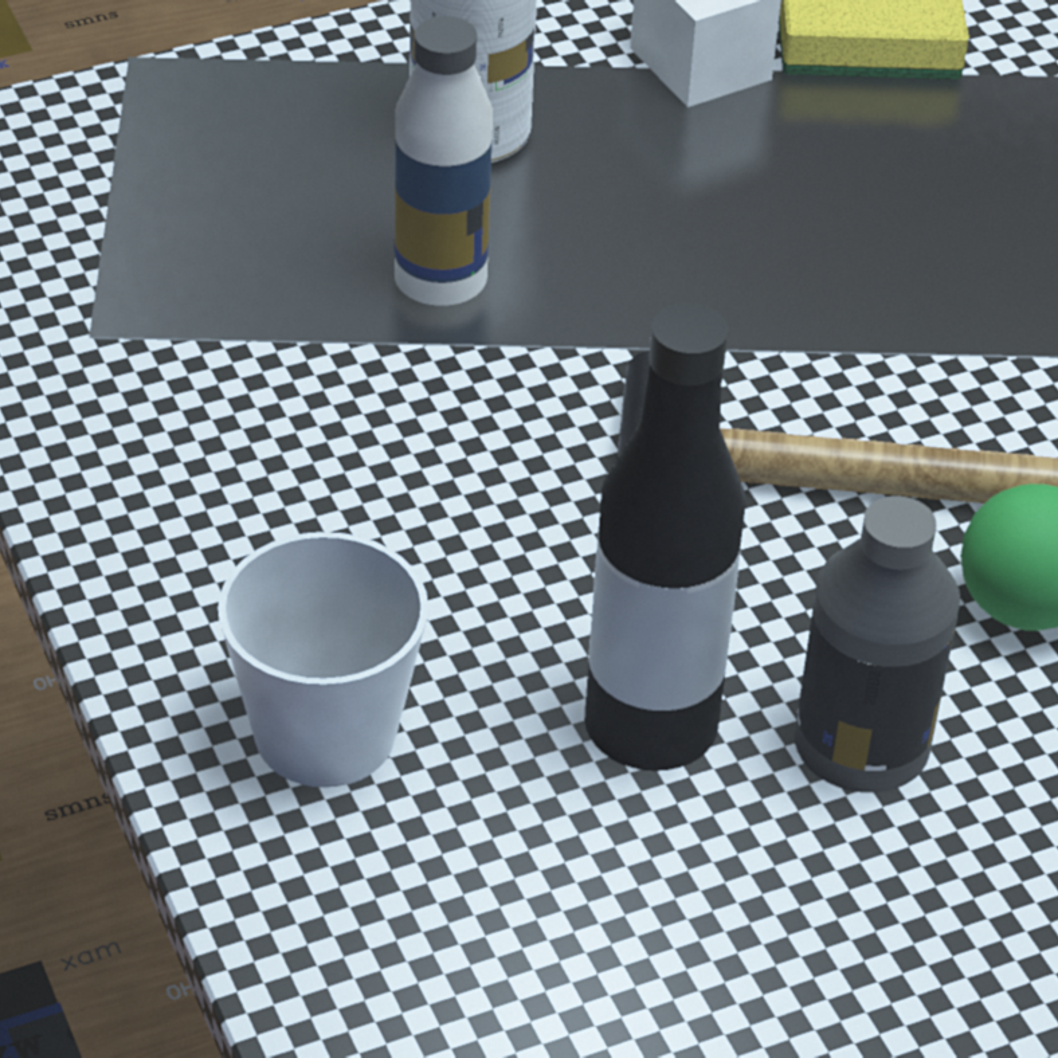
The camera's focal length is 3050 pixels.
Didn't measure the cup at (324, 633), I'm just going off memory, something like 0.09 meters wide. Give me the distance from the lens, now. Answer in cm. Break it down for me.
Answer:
Actual size ≈ 8.5 cm
Edges: (238, 684), (423, 629)
Apparent size = √((423 − 238)² + (684 − 629)²) = 193 px
Distance = focal length × actual size ÷ apparent size = 3050 × 8.5 ÷ 193 = 134.3 cm
